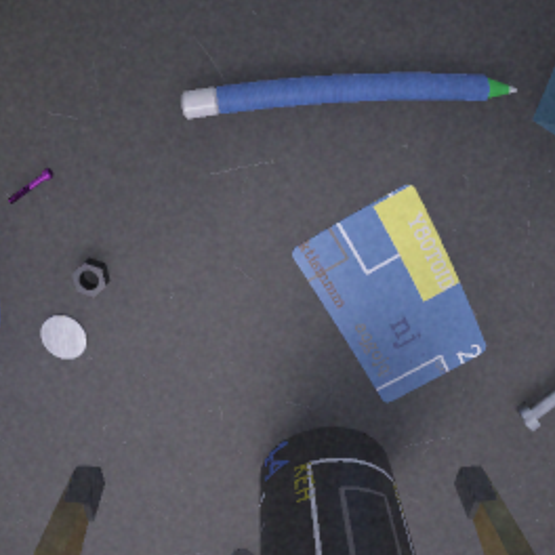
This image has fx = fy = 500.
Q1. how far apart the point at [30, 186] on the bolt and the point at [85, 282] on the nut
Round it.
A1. 5 cm

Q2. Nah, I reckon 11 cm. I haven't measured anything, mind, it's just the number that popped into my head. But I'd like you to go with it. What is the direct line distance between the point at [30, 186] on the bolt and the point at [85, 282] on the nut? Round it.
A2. 5 cm

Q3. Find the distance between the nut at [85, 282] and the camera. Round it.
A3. 19 cm

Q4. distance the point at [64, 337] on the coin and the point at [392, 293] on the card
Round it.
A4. 14 cm

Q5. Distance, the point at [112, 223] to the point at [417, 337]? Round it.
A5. 13 cm

